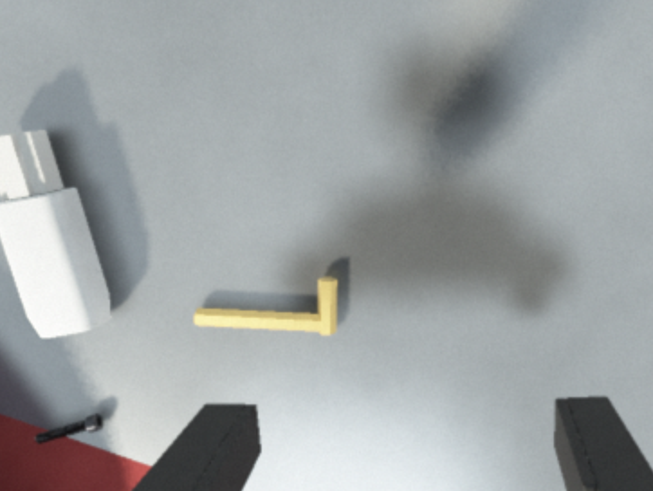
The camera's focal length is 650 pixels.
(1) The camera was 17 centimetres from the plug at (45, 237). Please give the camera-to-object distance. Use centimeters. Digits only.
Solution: 17
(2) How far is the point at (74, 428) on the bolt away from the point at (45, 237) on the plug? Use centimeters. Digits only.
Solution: 5.6
